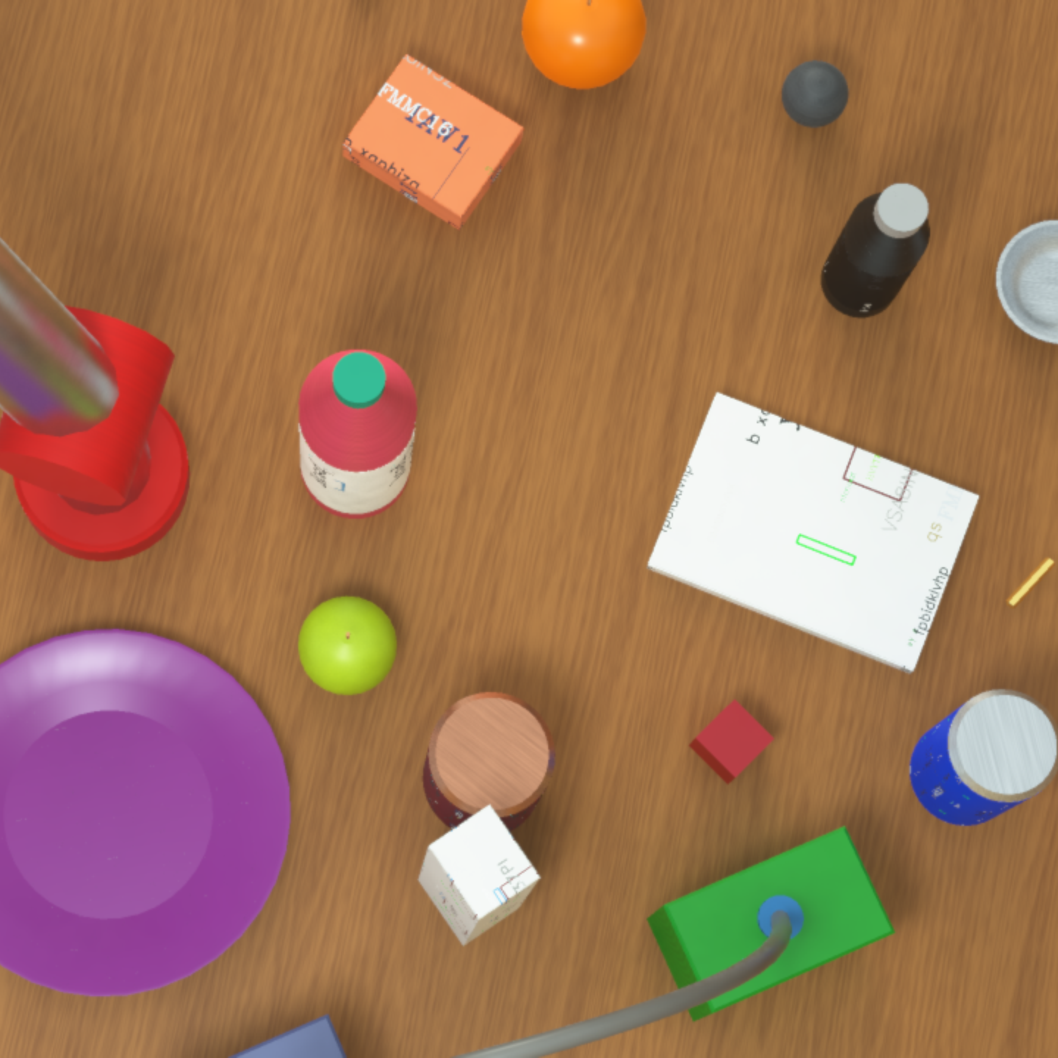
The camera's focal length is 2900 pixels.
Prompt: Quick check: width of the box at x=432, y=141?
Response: 0.09 m

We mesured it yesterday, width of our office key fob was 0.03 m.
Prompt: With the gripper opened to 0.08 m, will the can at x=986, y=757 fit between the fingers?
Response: Yes

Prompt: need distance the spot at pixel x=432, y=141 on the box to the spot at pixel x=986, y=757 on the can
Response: 0.53 m

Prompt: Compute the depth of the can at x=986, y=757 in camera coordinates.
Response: 1.68 m

